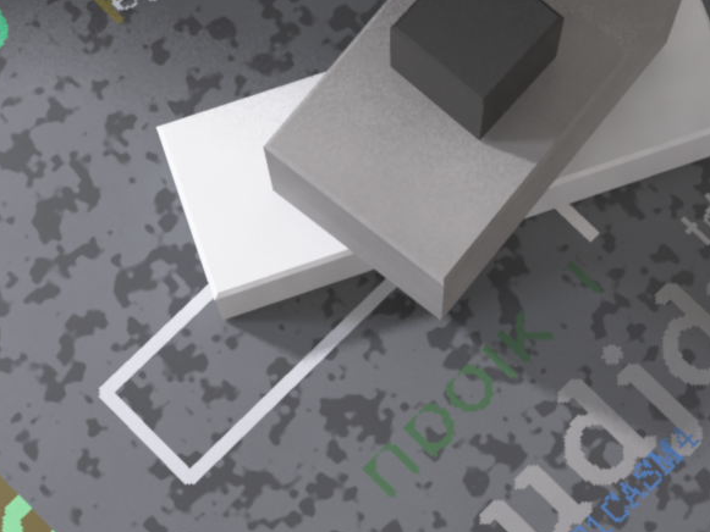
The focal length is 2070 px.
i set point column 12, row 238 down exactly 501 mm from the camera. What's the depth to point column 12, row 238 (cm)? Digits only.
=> 50.1
